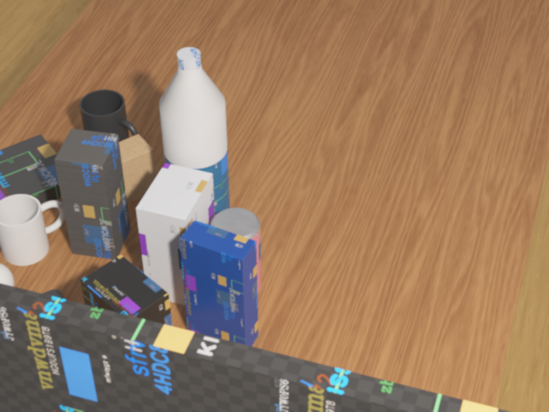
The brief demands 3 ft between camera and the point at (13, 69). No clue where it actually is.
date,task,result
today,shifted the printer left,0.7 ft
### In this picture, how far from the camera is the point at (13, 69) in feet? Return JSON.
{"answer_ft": 11.2}

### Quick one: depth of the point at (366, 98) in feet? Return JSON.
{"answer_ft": 5.9}

